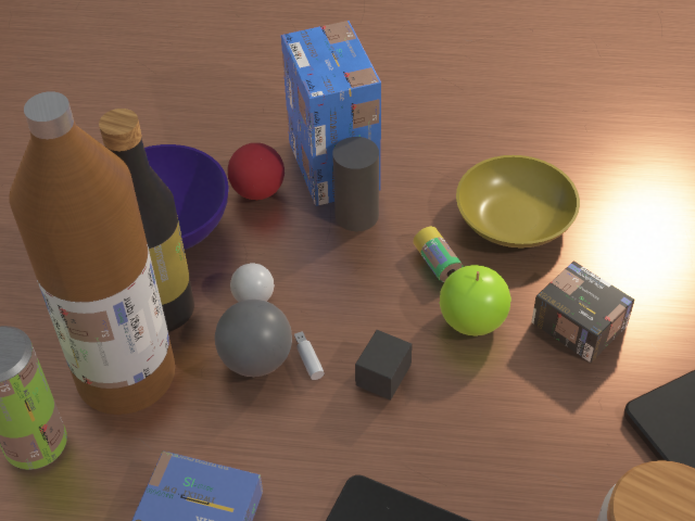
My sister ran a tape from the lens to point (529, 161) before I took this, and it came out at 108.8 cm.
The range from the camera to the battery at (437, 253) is 101.6 cm.
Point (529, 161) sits 108.8 cm from the camera.
